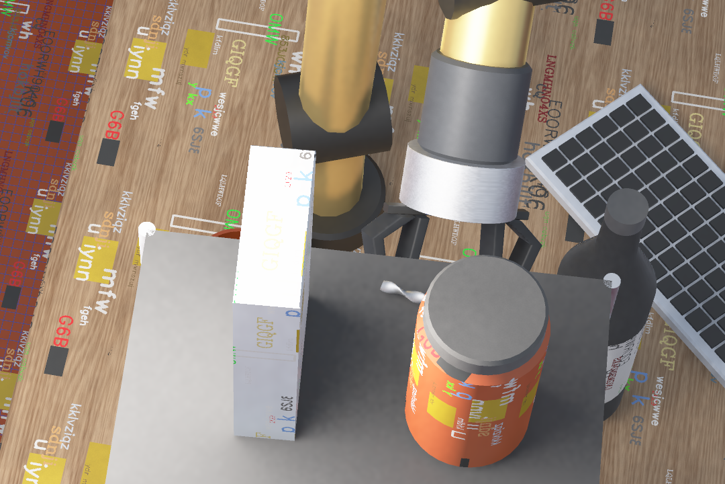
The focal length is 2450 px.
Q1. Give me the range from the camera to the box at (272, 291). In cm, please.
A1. 127 cm.

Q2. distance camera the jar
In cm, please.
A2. Close to 129 cm.

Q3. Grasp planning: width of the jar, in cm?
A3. Somewhere near 7 cm.

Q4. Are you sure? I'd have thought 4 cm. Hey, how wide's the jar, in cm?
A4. About 7 cm.

